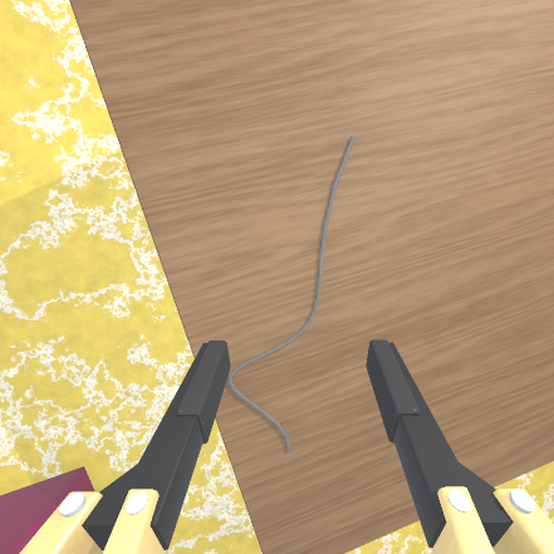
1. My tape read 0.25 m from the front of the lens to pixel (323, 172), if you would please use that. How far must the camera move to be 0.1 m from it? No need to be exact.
0.15 m
